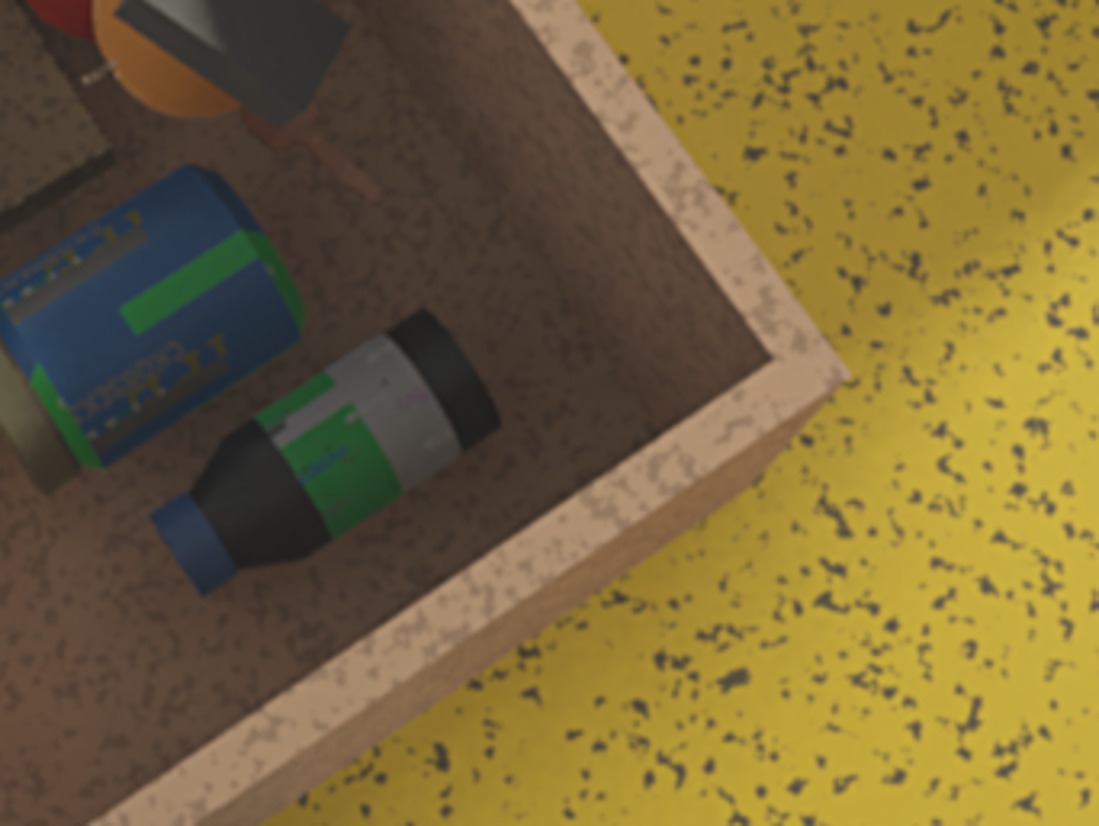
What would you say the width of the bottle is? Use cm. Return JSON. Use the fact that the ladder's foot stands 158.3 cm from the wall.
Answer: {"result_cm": 4.3}
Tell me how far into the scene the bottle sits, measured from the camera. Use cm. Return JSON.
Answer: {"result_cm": 75.8}
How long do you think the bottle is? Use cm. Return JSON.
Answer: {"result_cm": 10.4}
